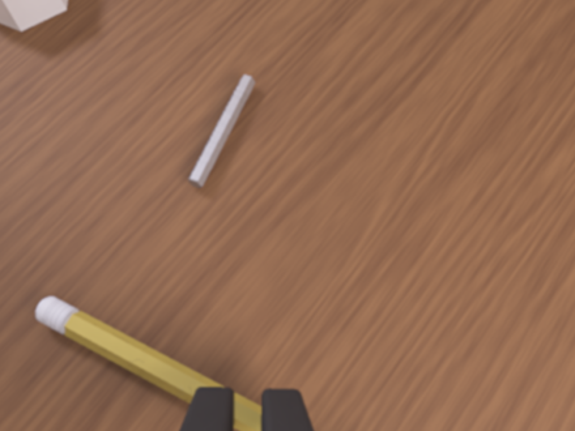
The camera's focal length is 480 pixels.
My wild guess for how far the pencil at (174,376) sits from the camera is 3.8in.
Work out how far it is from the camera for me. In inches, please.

It's roughly 4.6in from the lens.

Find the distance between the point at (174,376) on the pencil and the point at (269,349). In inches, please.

roughly 1in

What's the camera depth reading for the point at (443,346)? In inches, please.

Its depth is about 5.2in.

